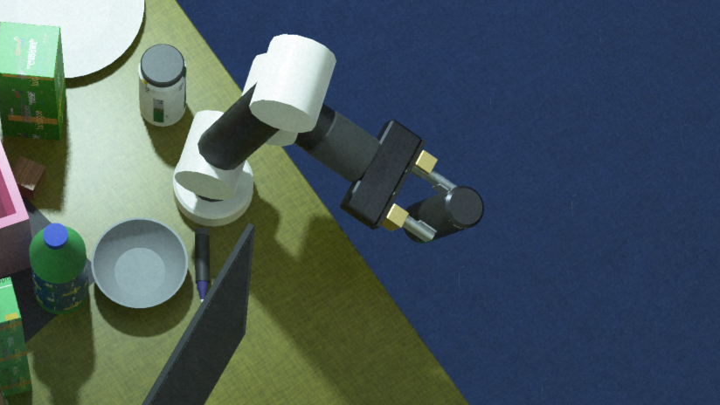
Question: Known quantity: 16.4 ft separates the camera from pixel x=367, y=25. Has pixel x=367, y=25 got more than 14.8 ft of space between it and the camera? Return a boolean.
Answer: True

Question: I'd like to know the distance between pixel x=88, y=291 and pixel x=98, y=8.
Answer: 1.6 ft.

